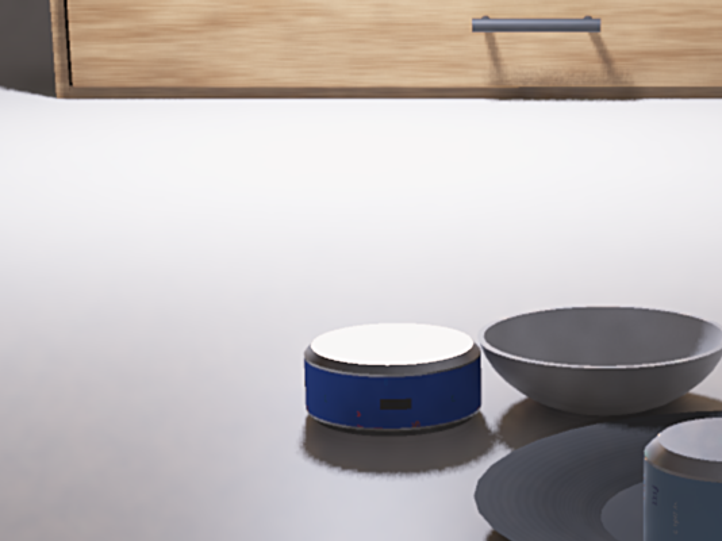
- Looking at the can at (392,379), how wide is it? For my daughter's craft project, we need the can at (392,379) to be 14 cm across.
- about 8 cm
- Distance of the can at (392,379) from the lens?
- about 121 cm
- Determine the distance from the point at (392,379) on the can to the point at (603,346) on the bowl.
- about 15 cm
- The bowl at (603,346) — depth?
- about 133 cm
